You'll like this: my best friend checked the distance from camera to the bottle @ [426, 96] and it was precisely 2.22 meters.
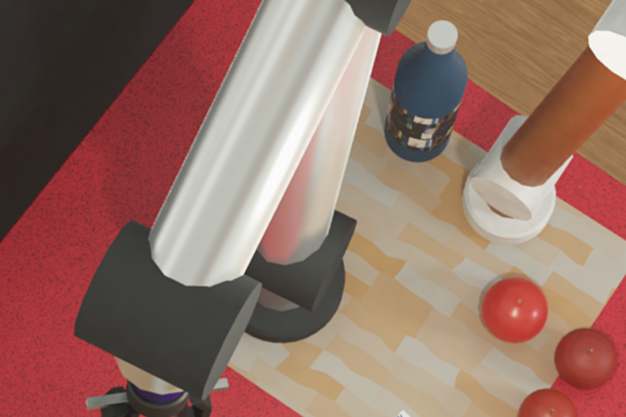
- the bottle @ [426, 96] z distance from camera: 2.22 meters
